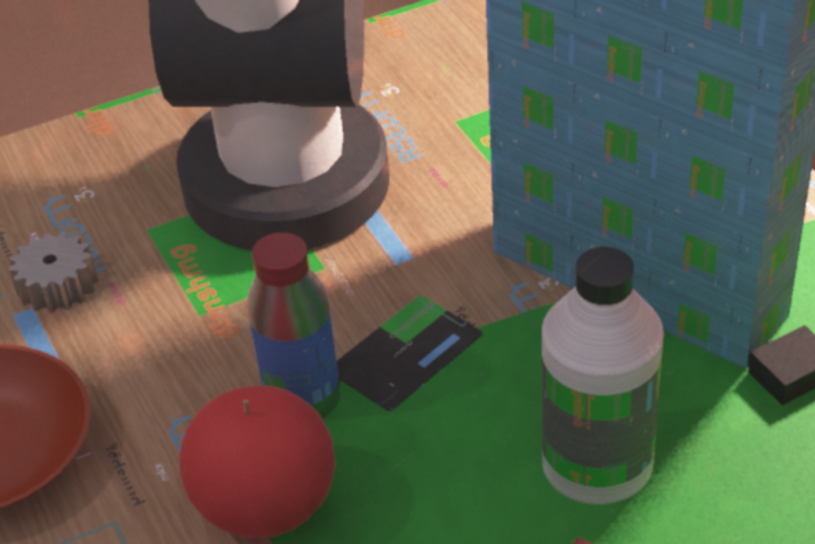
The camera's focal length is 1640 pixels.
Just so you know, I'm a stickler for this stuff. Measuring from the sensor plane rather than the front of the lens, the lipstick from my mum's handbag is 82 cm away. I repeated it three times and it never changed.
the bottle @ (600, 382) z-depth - 85 cm
